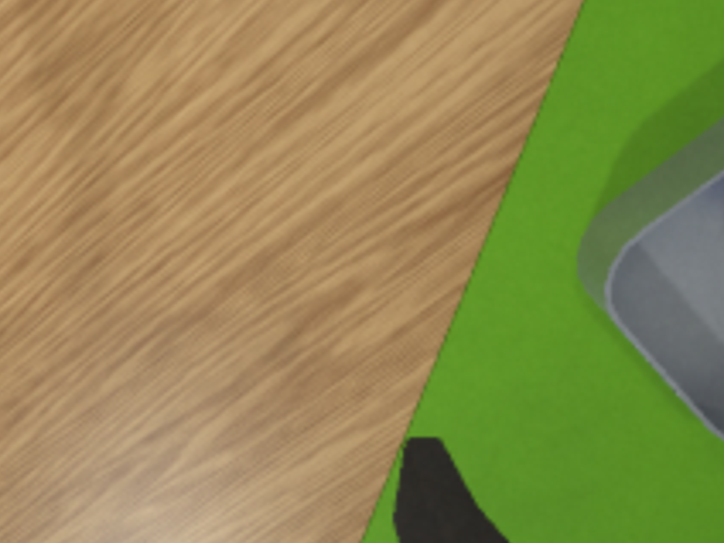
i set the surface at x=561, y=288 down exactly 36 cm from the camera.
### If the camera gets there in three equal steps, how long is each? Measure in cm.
12cm

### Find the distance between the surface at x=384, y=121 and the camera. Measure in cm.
31.5cm

